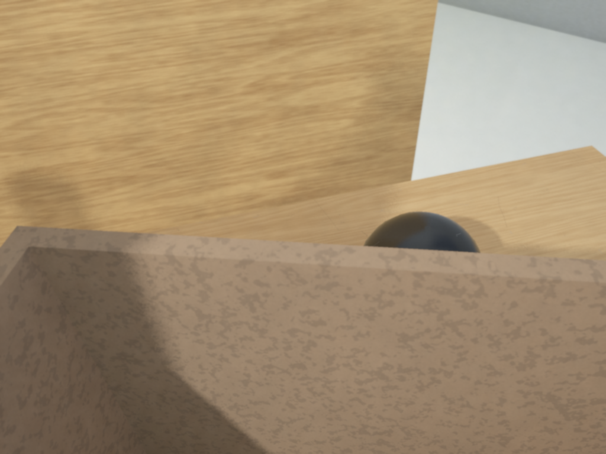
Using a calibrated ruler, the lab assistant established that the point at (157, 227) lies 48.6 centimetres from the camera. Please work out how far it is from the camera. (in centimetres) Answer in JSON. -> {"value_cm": 48.6}
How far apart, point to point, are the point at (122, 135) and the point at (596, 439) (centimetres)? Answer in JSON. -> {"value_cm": 38.8}
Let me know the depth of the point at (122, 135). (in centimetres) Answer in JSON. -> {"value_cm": 41.4}
